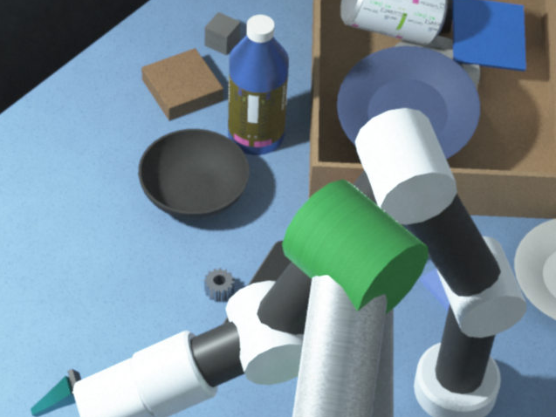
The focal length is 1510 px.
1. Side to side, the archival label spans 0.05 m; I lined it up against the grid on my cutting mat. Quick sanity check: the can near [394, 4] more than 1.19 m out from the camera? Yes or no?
yes
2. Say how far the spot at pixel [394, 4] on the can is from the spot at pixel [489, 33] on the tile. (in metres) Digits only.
0.14
